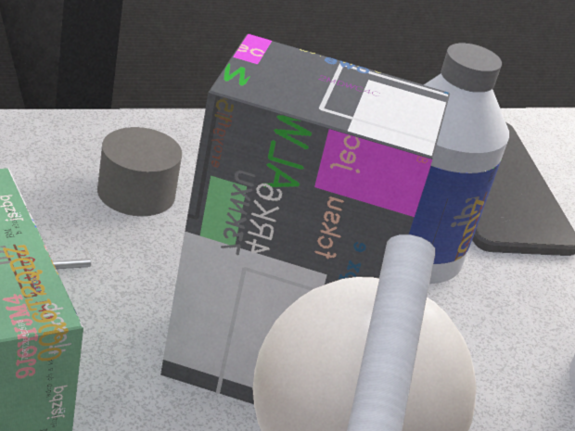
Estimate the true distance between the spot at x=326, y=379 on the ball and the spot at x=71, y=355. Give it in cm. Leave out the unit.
23.6
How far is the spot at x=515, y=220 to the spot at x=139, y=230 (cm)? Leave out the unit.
24
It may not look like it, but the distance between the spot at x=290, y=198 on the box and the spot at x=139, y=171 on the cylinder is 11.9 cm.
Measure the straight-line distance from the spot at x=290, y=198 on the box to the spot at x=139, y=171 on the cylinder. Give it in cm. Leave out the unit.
11.9
